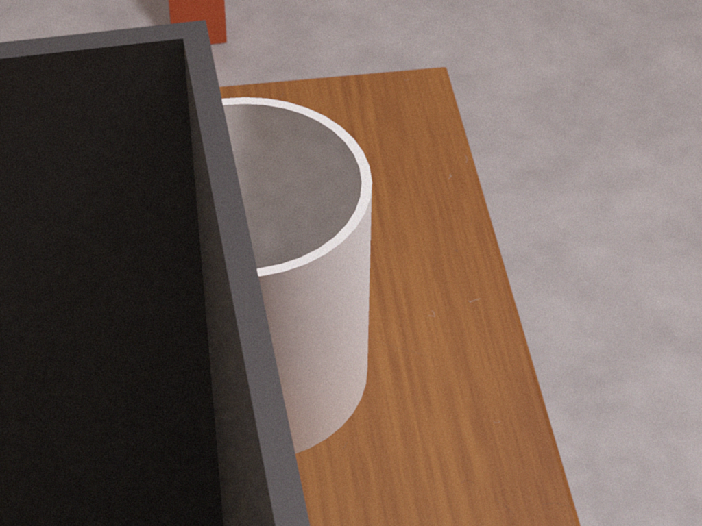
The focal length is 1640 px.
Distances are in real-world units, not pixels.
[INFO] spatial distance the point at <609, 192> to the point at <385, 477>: 117.6 cm.
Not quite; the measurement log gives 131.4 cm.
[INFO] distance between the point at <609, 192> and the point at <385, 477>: 131.4 cm.
